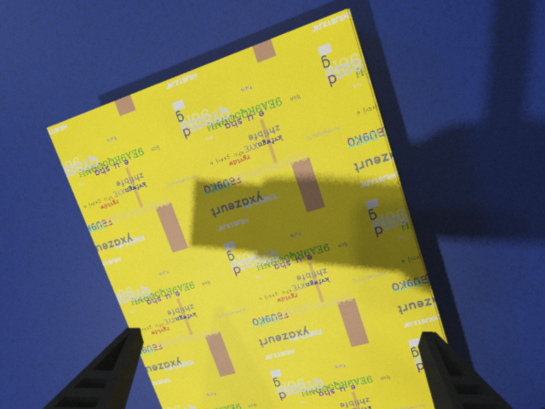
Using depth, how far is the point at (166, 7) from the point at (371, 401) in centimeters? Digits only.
20.8

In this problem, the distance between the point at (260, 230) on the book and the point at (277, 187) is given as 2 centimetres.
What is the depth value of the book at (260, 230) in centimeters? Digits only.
17.6

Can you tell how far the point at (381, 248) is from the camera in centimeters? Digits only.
17

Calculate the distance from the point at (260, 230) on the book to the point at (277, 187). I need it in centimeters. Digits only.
2

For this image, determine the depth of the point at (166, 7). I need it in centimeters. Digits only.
19.8

